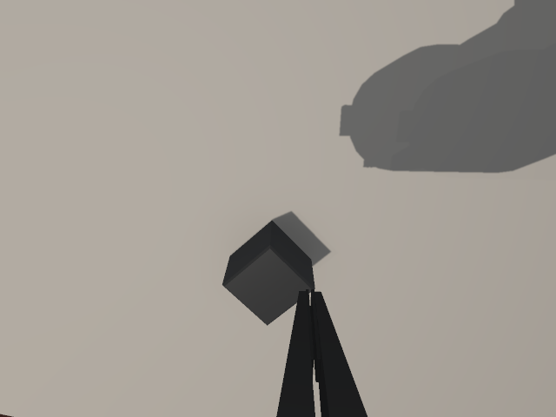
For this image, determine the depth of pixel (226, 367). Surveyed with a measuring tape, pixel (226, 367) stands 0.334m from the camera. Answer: 0.334m
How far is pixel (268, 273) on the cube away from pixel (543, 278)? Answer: 0.205m
